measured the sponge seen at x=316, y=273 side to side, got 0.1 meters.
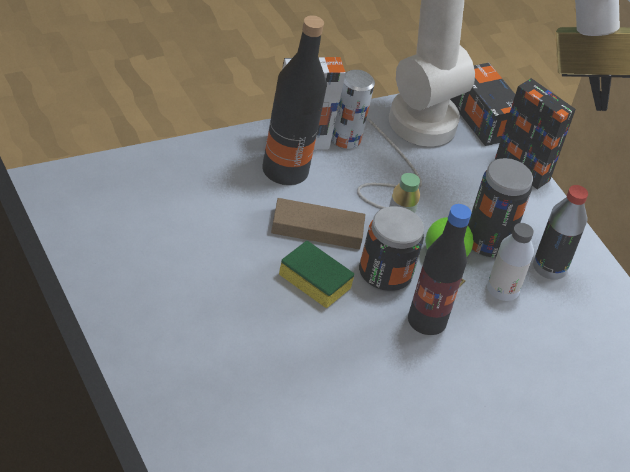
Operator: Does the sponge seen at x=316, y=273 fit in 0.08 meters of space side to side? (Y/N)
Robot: N.
